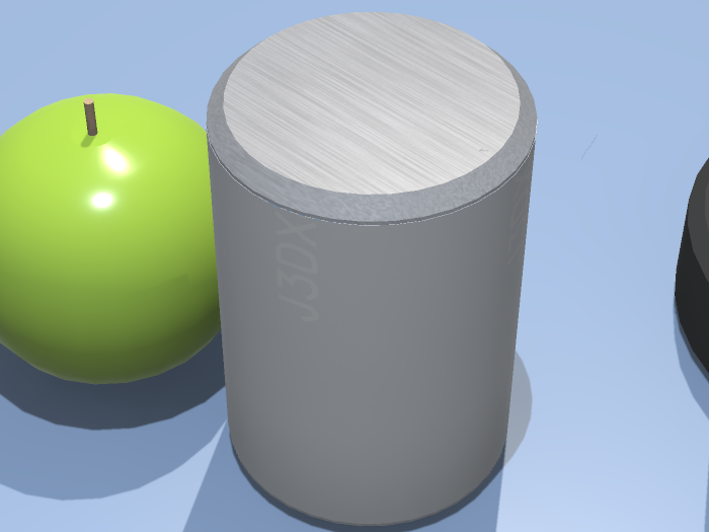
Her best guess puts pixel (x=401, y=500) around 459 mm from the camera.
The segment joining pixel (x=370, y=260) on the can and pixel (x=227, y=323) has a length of 59 mm.
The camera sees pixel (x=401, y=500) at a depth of 411 mm.
